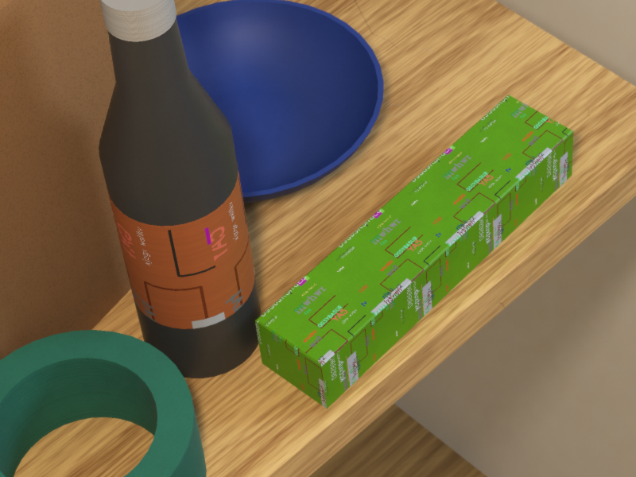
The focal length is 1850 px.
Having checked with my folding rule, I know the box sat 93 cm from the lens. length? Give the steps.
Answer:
Distance: about 93.0 cm (as stated)
Edges: (280, 375), (549, 118)
Apparent size = sqrt((549 - 280)^2 + (375 - 118)^2) = 372 px
Physical size = distance * apparent size / focal length = 93.0 * 372 / 1850 = 18.7 cm
